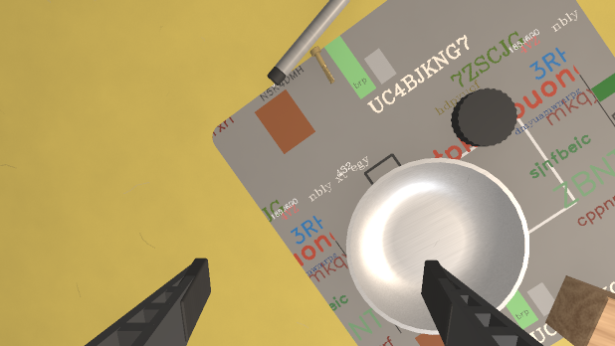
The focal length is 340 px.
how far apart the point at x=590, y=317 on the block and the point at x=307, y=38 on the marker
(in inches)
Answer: 10.2 inches
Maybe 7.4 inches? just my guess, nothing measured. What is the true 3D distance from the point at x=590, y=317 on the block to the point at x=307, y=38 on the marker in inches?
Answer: 10.2 inches
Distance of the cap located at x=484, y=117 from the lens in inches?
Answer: 9.1 inches
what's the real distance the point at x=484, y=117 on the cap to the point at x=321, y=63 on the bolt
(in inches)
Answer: 4.6 inches
